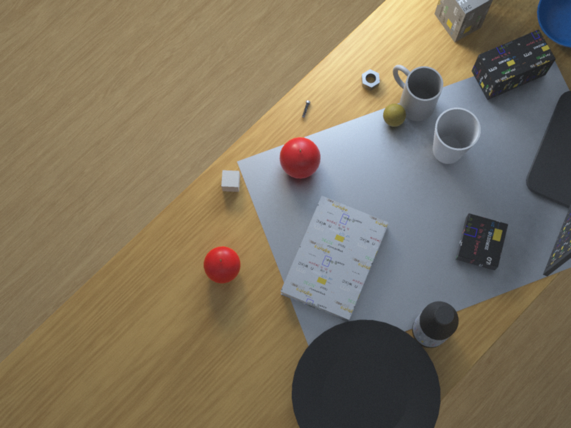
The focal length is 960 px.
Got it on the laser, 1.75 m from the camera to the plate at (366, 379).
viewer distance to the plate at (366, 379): 1.75 m
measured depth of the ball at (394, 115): 1.85 m
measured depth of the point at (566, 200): 1.83 m
